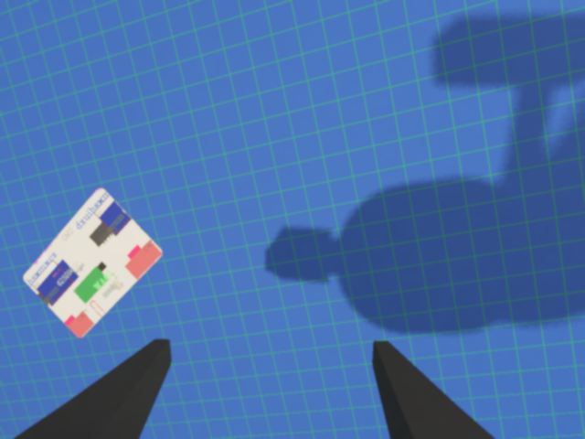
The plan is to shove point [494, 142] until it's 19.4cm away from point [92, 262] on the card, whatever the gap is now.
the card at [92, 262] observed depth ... 24.5cm
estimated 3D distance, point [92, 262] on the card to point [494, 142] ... 23.4cm
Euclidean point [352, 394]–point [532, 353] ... 9.8cm
